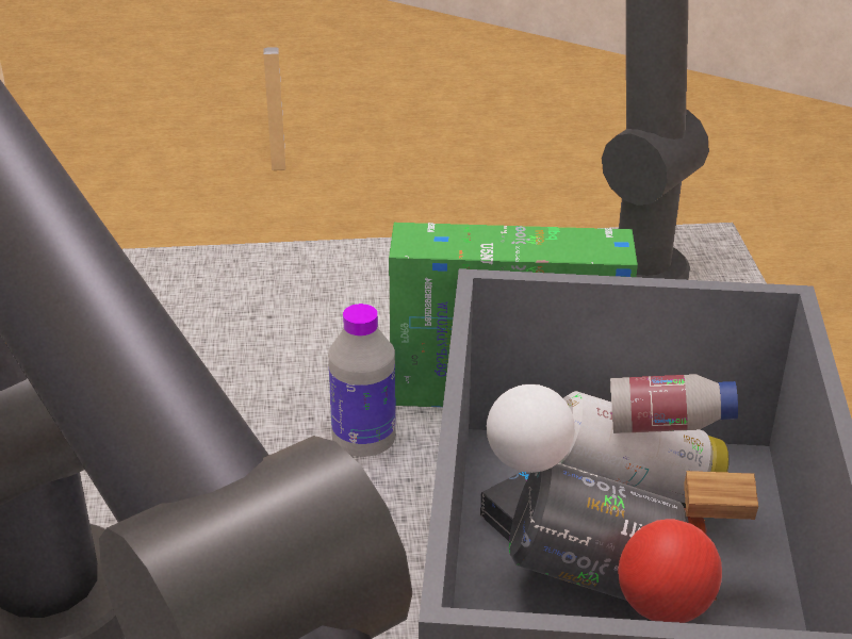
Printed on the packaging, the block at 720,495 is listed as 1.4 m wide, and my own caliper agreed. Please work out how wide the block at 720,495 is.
That 1.4 m doesn't fit this picture. I'd estimate 1.4 inches.

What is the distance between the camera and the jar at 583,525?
around 38.4 inches

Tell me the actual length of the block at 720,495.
around 2.1 inches

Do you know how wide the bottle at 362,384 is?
around 2.2 inches

